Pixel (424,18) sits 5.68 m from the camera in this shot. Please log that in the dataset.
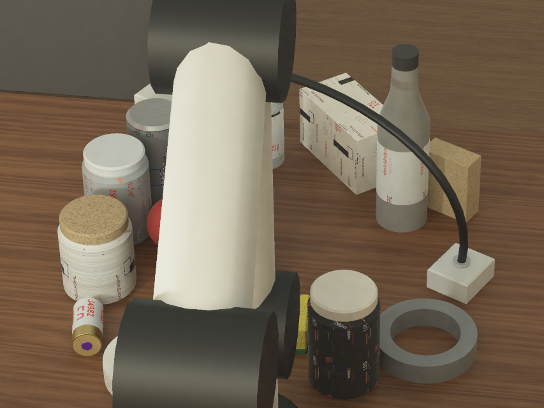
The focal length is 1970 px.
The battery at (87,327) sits 2.76 m from the camera.
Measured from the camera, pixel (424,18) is 5.68 m away.
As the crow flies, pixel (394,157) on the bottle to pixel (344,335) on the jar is 0.39 m.
